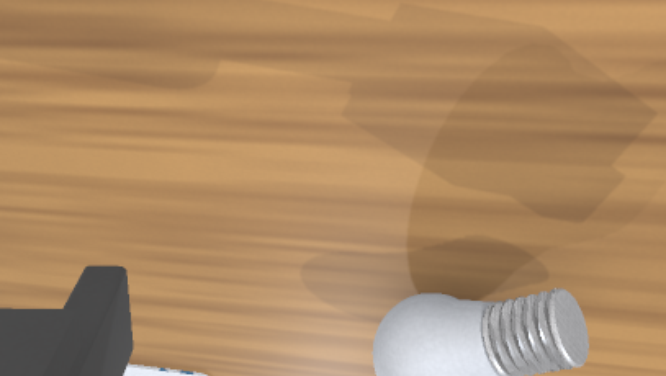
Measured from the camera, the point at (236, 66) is 13.8 centimeters away.
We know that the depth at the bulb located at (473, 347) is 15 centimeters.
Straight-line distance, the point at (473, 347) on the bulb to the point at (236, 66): 6.3 centimeters.
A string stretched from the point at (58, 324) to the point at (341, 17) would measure 5.7 centimeters.
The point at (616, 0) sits 11.1 centimeters from the camera.
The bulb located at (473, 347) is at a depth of 15 centimeters.
